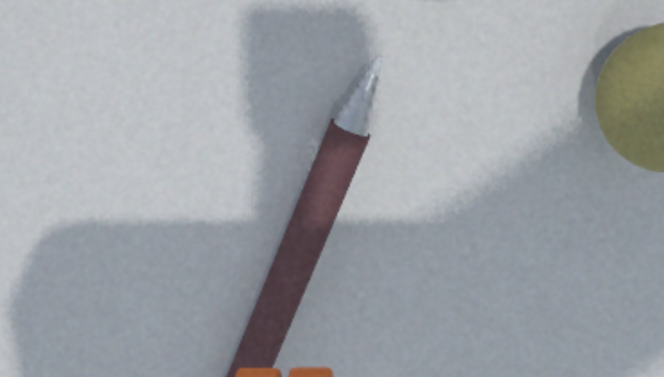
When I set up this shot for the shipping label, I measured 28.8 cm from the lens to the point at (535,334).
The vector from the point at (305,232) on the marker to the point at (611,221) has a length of 10 cm.
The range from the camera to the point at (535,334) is 28.8 cm.
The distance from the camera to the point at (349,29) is 25.7 cm.
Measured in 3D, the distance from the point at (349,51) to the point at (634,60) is 8.2 cm.
